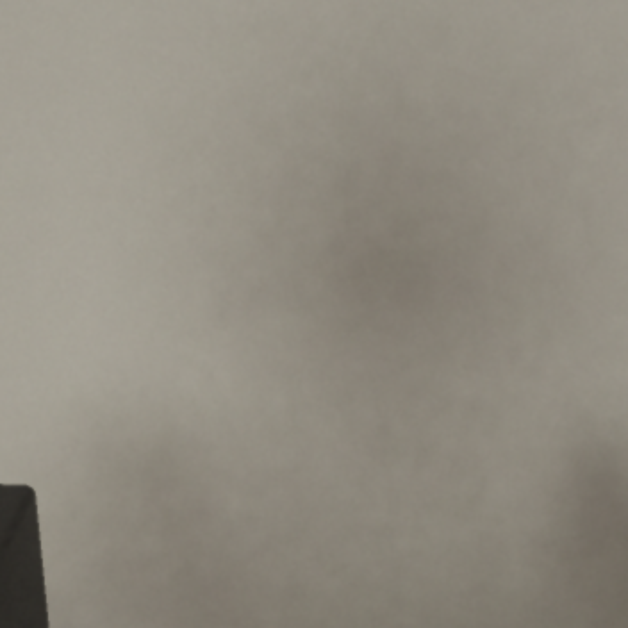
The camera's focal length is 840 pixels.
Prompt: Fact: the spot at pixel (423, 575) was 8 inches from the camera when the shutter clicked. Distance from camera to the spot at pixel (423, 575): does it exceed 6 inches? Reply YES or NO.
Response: YES

